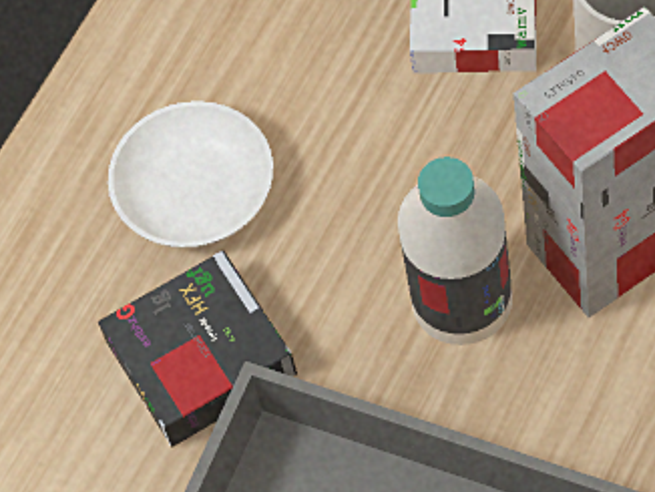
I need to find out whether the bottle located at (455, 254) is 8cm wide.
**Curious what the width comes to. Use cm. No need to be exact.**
6

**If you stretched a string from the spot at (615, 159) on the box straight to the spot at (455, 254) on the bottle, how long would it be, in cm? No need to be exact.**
11

